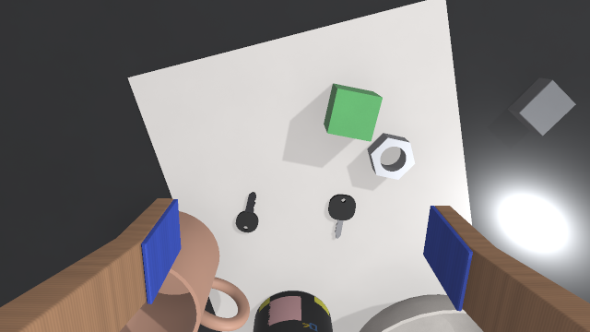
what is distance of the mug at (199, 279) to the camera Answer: About 294 mm
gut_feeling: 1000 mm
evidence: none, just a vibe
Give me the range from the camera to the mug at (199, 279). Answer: About 294 mm
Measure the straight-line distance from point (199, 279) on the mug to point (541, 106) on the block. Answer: About 294 mm
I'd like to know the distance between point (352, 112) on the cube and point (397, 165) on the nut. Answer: About 70 mm
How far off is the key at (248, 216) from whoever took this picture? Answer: About 345 mm
